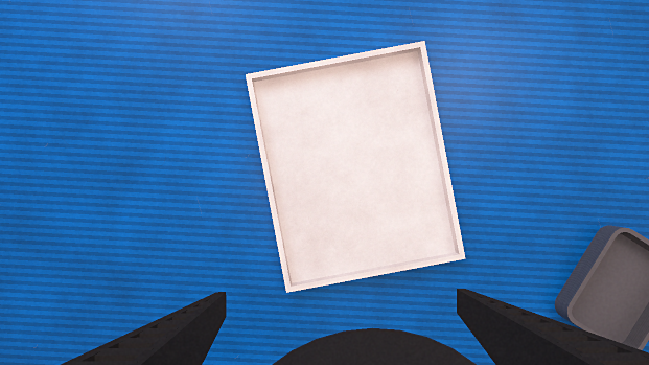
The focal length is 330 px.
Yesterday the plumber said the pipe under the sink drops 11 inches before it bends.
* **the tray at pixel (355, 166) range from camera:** 13.9 inches
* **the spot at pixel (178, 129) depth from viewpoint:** 14 inches
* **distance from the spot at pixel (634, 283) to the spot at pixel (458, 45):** 12.5 inches
